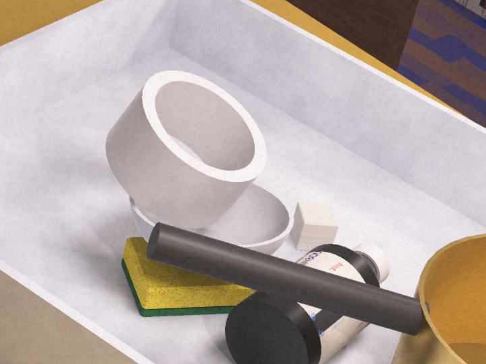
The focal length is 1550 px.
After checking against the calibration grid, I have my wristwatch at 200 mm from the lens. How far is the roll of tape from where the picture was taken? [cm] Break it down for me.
Actual size ≈ 9.2 cm
Edge pixels: (129, 105), (241, 195)
Apparent size = √((241 − 129)² + (195 − 105)²) = 144 px
Distance from the camera = focal length × actual size / apparent size = 1550 × 9.2 / 144 = 99.0 cm
